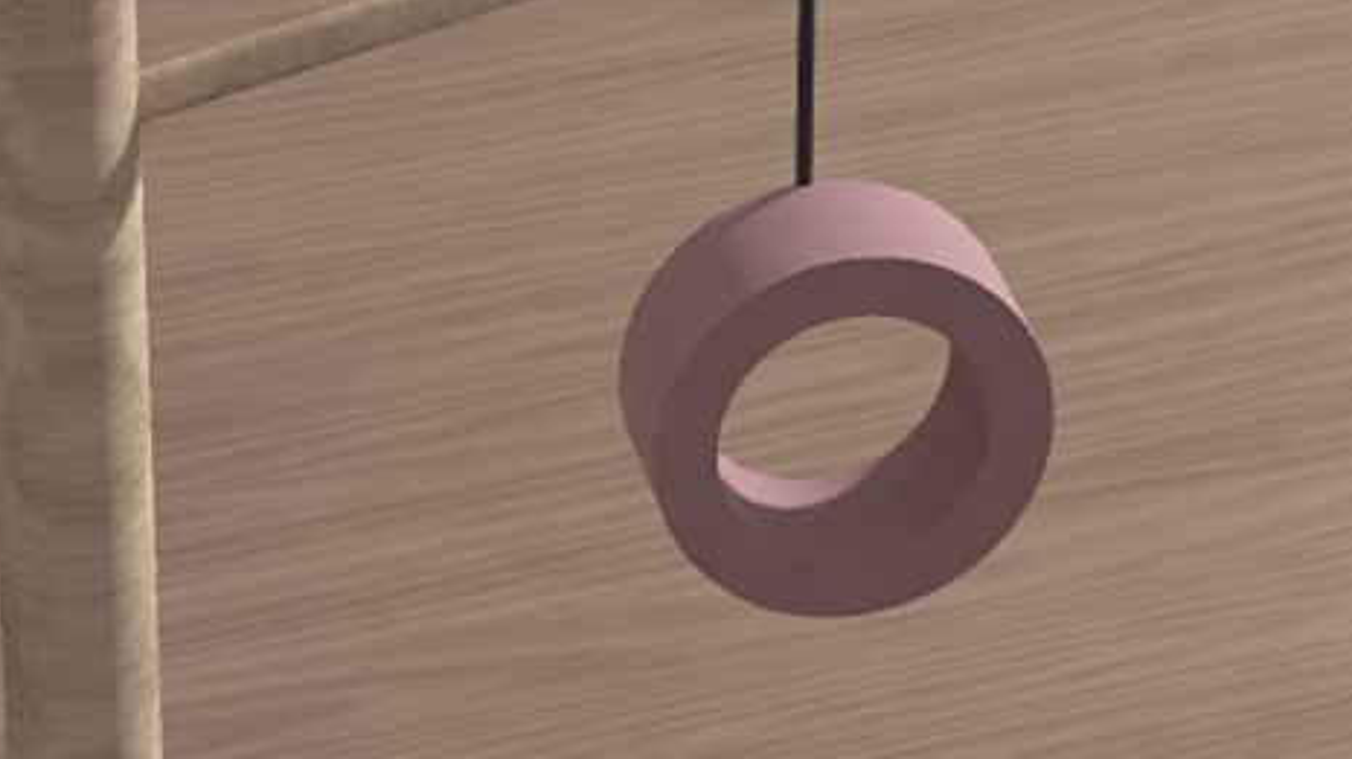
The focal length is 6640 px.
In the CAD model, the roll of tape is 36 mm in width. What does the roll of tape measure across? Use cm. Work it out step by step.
True span = 3.6 cm (your figure)
So the width is 3.6 cm.
